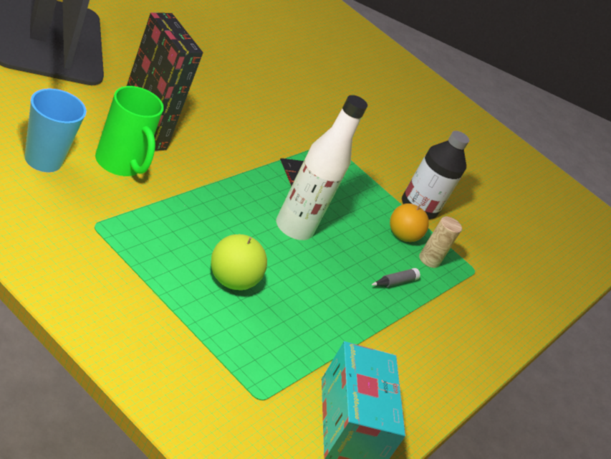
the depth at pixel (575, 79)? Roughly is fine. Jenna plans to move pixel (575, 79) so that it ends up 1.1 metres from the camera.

4.4 metres.

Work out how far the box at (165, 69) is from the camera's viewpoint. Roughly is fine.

1.4 metres.

